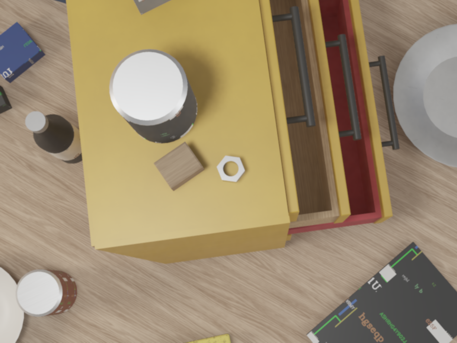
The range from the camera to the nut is 87.9 centimetres.
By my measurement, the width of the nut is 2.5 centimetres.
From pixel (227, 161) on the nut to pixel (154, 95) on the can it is 12.4 centimetres.
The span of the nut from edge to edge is 2.5 centimetres.
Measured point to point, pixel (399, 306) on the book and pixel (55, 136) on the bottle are 62.4 centimetres apart.
